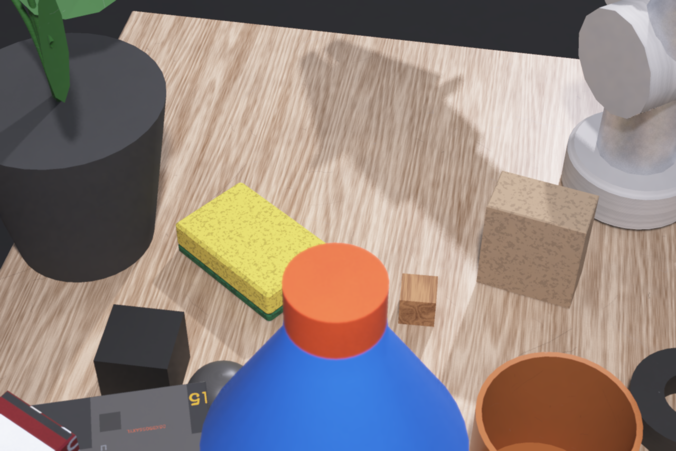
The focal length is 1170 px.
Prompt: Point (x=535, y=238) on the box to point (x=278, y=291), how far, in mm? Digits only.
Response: 157

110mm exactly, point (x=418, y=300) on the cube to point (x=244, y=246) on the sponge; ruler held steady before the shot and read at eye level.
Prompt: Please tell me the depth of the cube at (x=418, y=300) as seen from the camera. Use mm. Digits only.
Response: 681

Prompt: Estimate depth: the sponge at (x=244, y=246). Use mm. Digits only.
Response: 706

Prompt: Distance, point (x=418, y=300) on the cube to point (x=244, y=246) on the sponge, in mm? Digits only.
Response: 110

